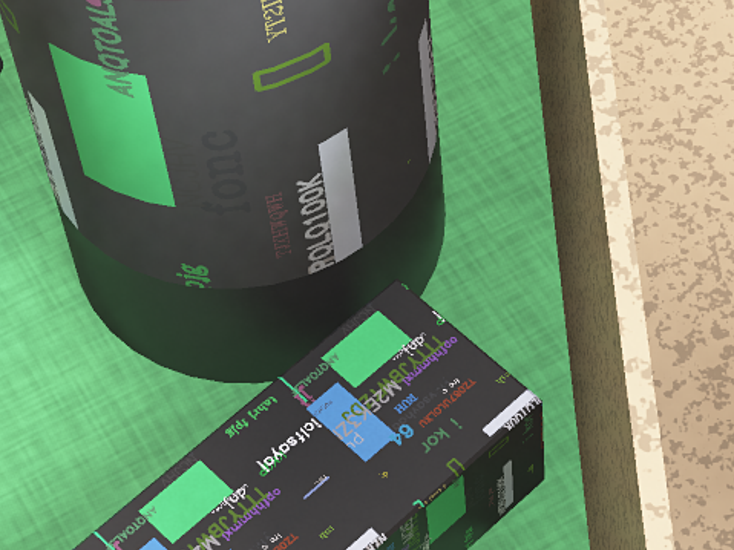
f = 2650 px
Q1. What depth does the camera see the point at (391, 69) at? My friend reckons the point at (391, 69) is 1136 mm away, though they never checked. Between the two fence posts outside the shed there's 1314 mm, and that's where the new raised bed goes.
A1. 540 mm

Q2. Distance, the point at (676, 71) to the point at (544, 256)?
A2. 61 mm

